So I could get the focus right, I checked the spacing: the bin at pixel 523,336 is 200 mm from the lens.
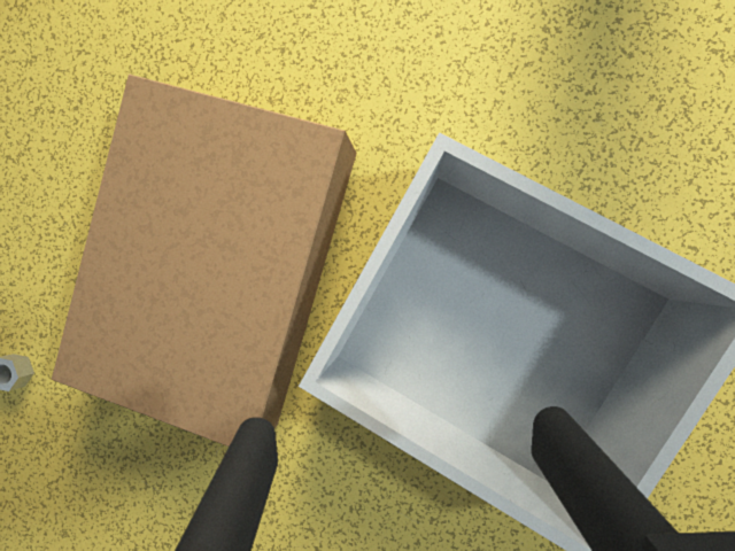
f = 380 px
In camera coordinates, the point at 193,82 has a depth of 224 mm.
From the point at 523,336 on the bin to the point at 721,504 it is 129 mm.
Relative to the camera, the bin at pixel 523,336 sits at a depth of 200 mm.
